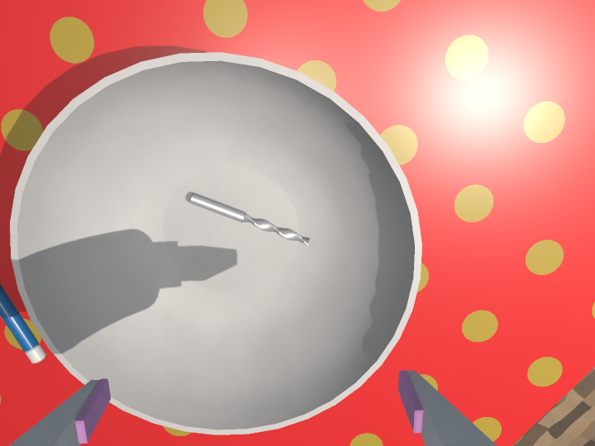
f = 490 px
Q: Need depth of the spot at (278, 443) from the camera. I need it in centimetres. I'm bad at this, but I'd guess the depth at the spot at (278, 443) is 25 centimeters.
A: 29.5
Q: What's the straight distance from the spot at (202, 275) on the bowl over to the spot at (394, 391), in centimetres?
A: 13.1
